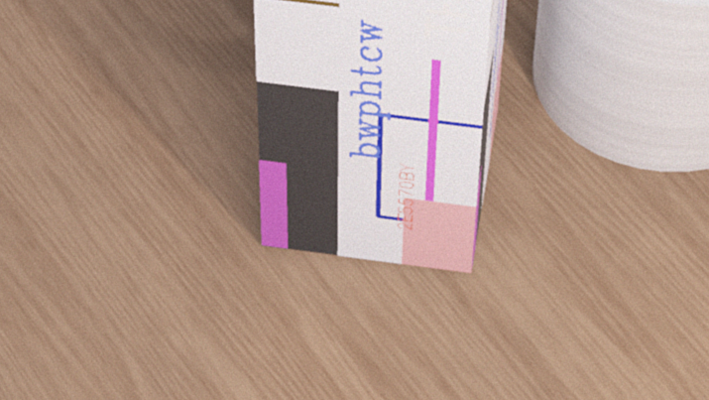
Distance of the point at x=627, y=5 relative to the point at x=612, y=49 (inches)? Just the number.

0.8

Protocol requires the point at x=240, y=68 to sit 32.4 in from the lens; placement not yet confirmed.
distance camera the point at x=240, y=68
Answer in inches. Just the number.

31.1

